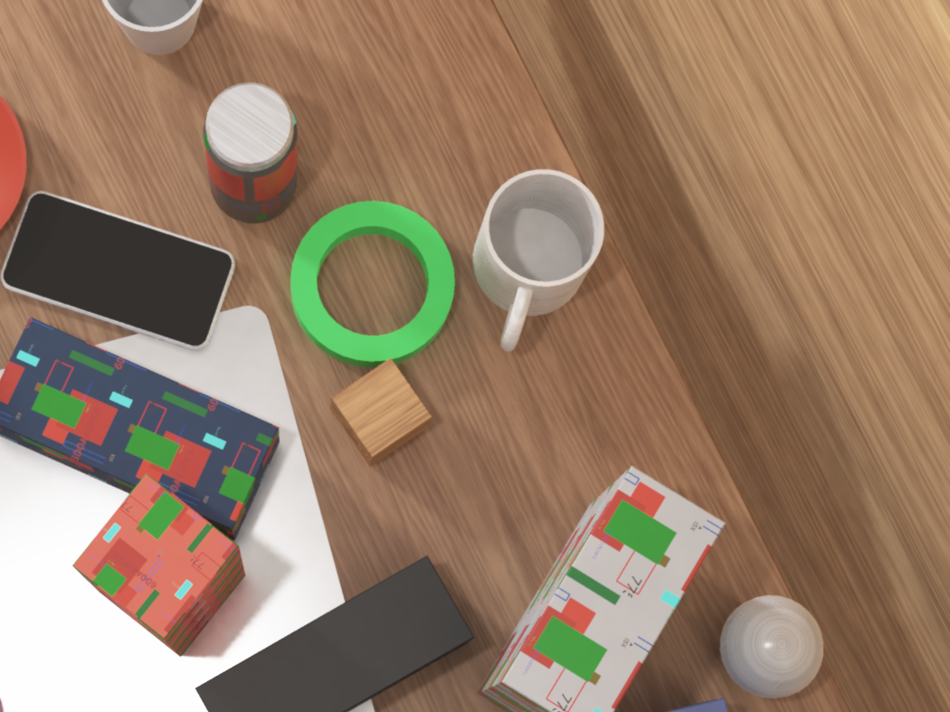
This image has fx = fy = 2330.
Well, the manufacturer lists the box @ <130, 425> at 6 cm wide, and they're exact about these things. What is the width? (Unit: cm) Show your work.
Physical size = 6.0 cm (as stated)
So the width is 6.0 cm.
